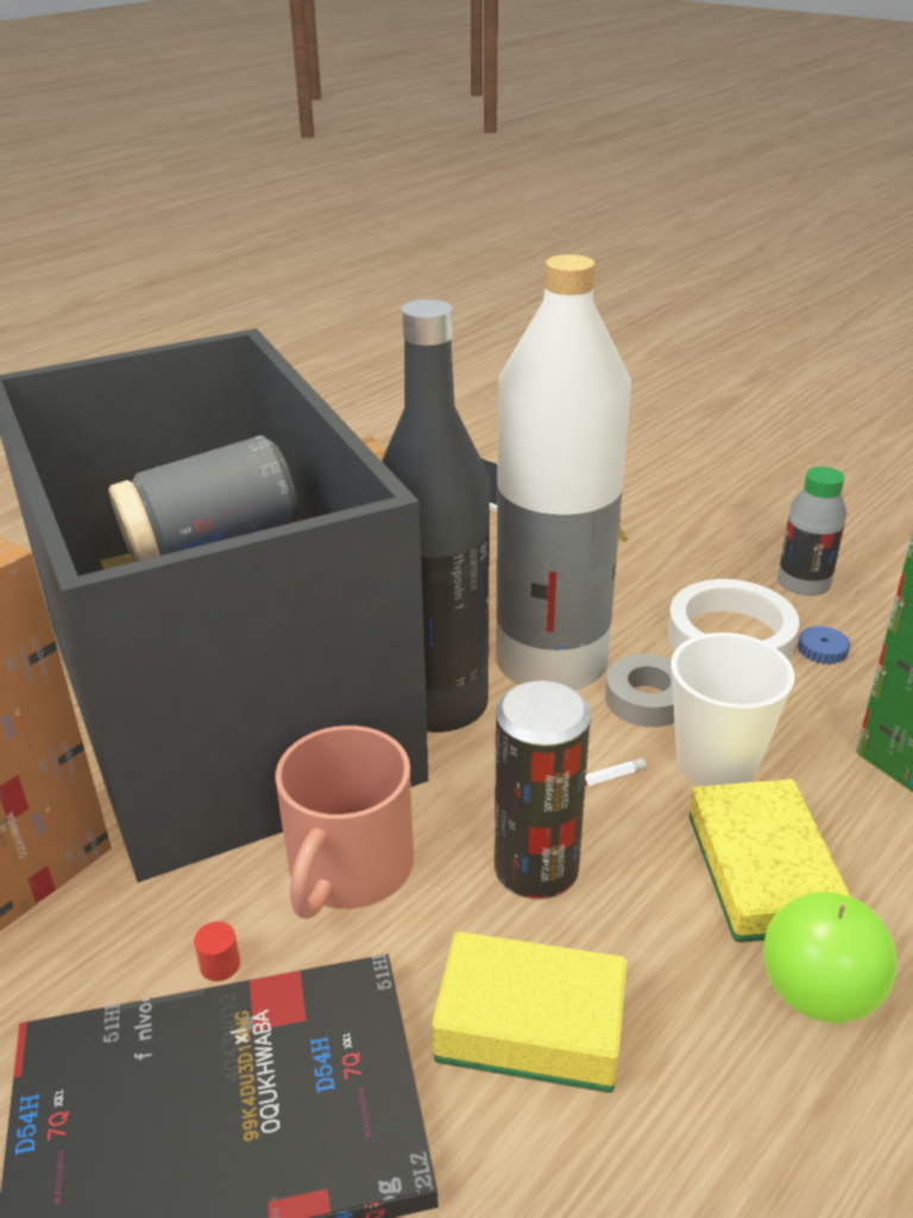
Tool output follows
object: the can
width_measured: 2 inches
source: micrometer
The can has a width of 2 inches.
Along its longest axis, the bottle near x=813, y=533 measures 4.3 inches.
